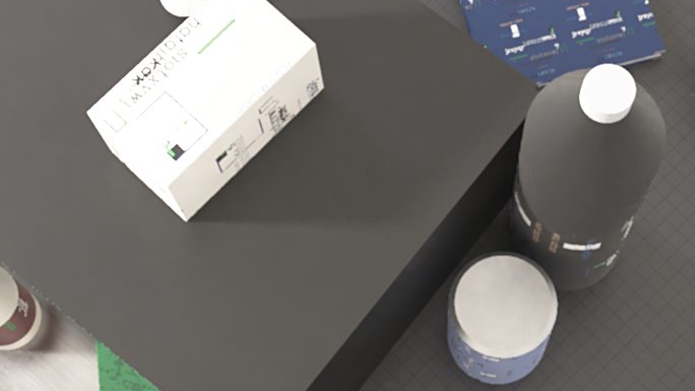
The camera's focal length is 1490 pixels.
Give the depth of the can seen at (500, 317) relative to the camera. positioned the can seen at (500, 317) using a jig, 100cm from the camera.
100cm
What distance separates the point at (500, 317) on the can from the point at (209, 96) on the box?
25.3cm
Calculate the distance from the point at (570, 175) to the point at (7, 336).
43.3cm
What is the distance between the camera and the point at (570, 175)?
88.4cm
